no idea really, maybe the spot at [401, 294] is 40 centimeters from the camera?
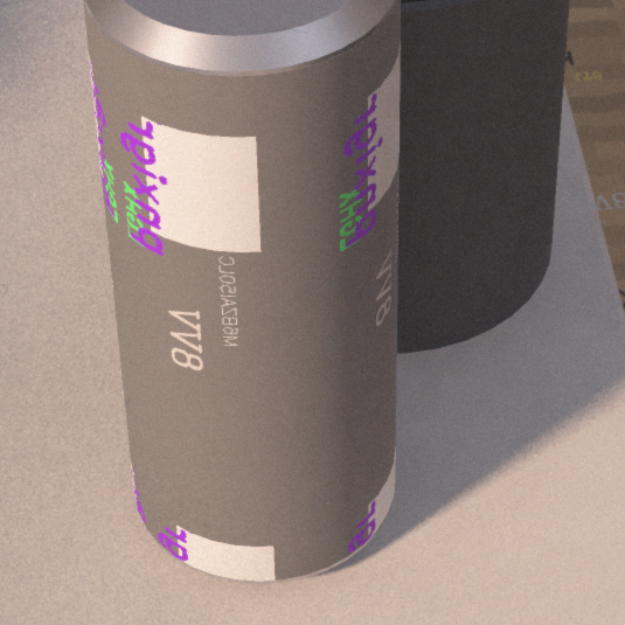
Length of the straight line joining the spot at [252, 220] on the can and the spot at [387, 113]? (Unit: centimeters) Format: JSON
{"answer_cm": 2.9}
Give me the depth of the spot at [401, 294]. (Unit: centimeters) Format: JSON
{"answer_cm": 47.8}
